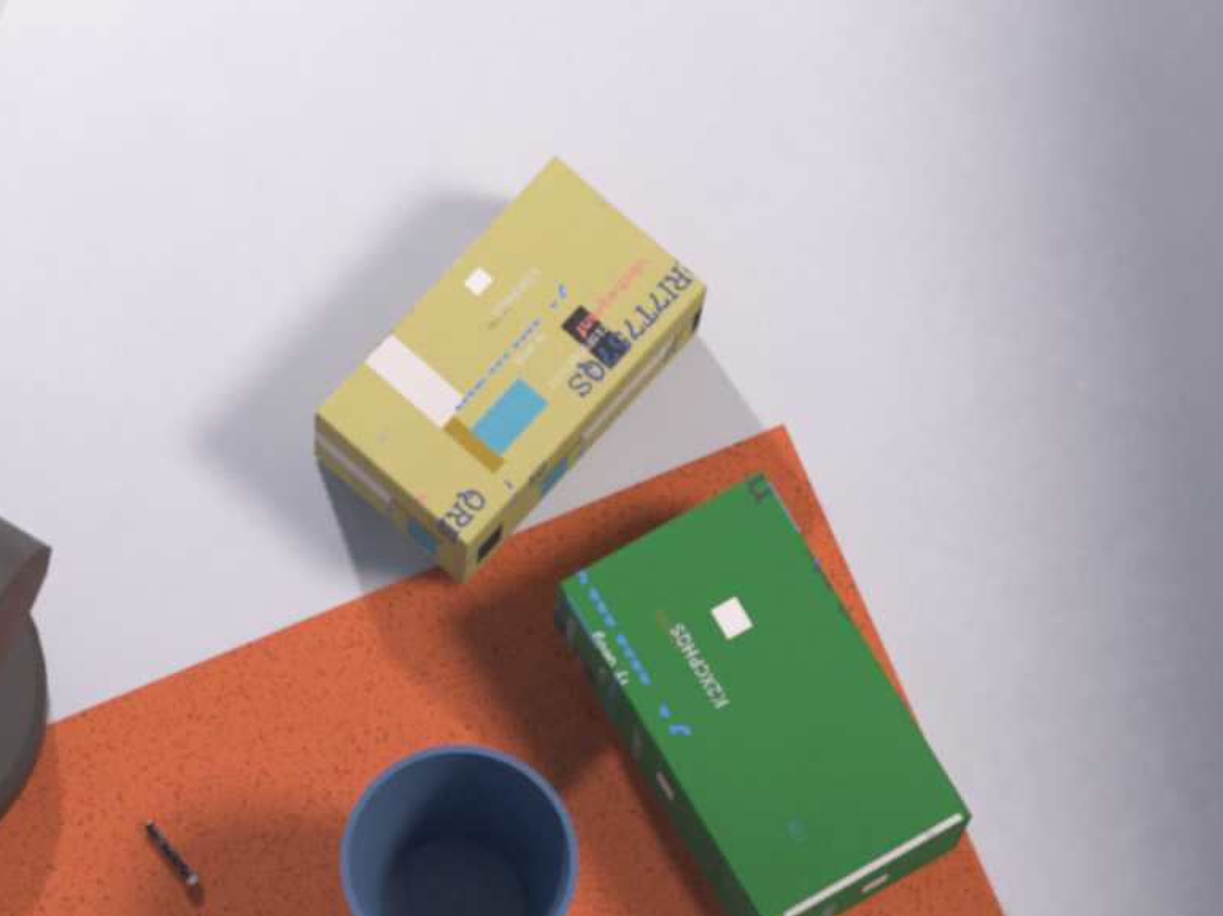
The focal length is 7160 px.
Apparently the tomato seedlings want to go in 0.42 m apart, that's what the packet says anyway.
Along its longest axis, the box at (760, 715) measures 0.16 m.
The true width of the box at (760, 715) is 0.1 m.
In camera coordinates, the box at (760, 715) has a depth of 2.66 m.
